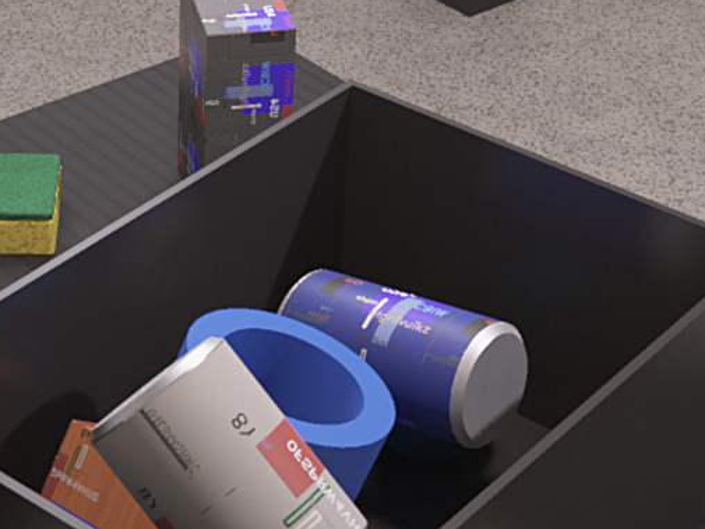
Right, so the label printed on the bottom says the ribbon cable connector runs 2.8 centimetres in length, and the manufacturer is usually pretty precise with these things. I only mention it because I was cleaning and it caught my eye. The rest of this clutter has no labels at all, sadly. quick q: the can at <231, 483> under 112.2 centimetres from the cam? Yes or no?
Yes.

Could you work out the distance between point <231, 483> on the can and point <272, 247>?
31 centimetres.

